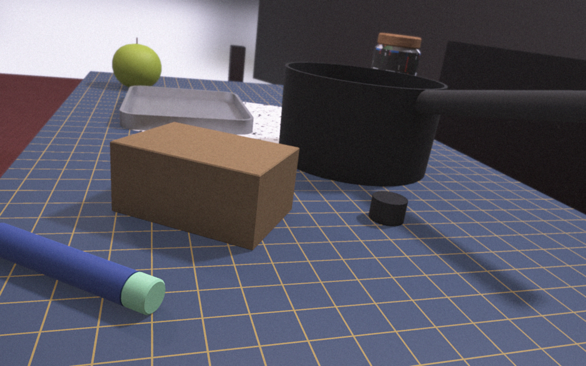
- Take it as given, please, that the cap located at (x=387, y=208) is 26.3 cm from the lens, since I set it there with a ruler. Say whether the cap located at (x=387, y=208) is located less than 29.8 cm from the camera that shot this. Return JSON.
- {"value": true}
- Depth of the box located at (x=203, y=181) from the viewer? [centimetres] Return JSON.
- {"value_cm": 21.7}
